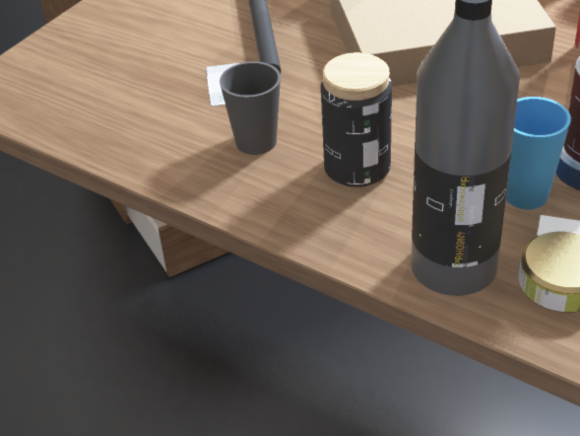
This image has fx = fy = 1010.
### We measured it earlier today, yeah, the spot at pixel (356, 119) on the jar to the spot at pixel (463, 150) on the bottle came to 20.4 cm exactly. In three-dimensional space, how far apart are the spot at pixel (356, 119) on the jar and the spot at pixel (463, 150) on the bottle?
Straight line: 20.4 cm.

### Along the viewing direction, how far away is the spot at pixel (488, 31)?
The camera is 83.6 cm from the spot at pixel (488, 31).

